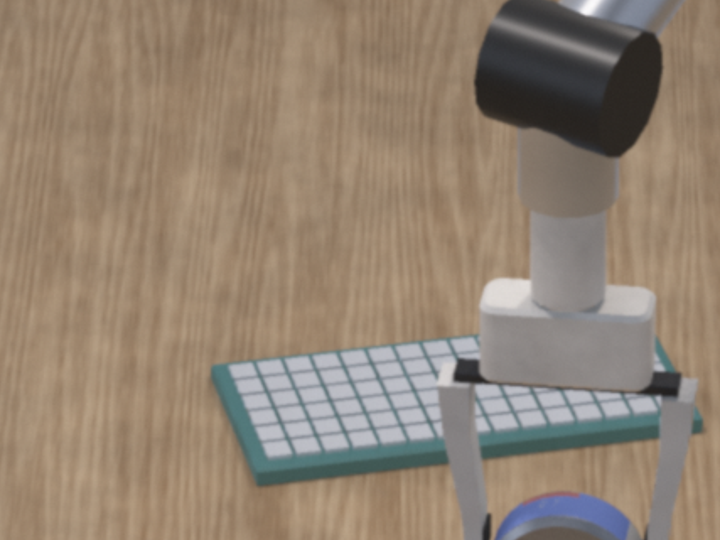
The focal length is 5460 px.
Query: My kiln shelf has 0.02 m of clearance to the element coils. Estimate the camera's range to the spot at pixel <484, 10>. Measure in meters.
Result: Roughly 4.06 m.
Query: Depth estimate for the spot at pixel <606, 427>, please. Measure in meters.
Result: Roughly 3.56 m.
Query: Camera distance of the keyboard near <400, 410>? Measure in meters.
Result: Roughly 3.57 m.
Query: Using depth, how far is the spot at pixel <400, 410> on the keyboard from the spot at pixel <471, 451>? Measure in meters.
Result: Roughly 0.64 m.
